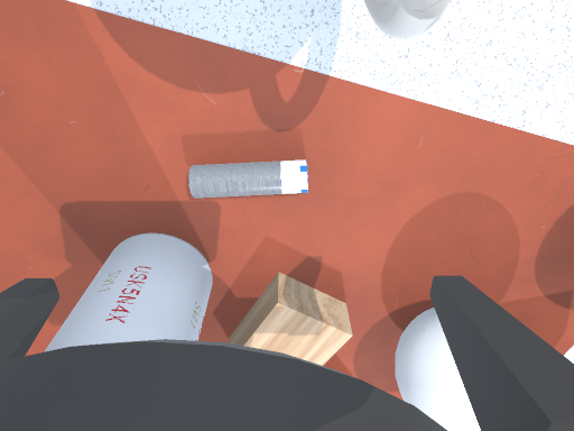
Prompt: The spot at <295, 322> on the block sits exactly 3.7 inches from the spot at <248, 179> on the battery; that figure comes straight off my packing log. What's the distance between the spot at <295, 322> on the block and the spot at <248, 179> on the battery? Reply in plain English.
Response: It comes to 3.7 inches.

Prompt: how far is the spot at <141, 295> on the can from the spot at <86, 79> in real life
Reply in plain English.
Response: Straight line: 4.2 inches.

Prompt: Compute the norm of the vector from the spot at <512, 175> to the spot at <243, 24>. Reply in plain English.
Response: I get 6.4 inches.

